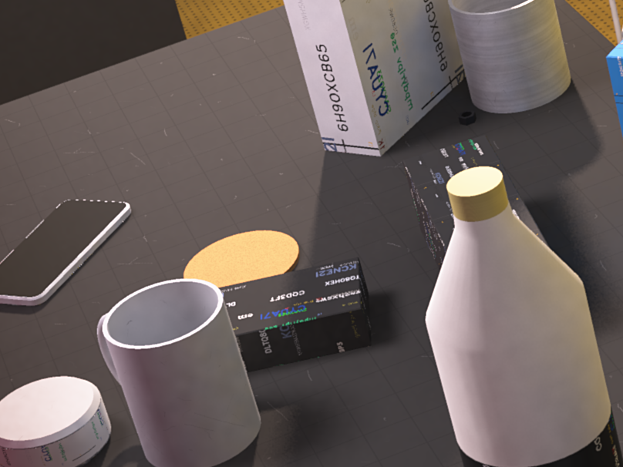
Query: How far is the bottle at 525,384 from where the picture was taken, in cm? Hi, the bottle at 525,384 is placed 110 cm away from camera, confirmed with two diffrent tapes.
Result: 110 cm
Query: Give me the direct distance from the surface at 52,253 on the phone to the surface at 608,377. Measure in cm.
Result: approx. 44 cm
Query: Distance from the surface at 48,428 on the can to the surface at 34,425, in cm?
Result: approx. 1 cm
